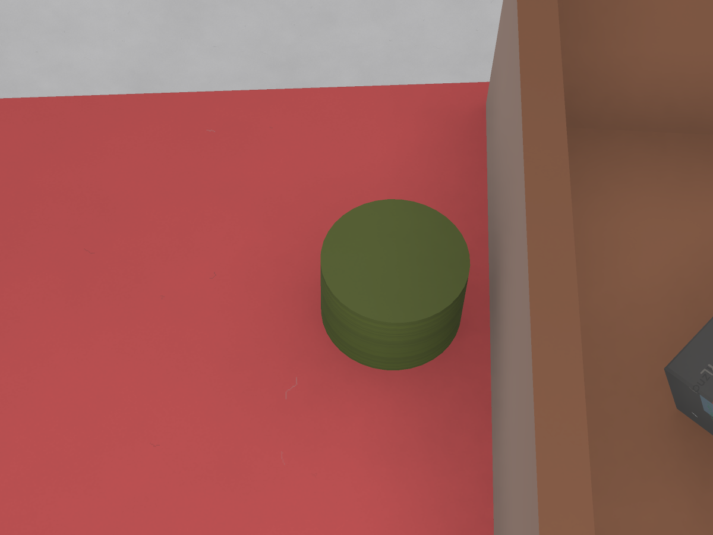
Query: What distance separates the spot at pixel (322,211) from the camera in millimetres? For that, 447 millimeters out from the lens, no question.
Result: 447
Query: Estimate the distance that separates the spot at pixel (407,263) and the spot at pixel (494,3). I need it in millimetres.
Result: 679
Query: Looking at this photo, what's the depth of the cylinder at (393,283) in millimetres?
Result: 390
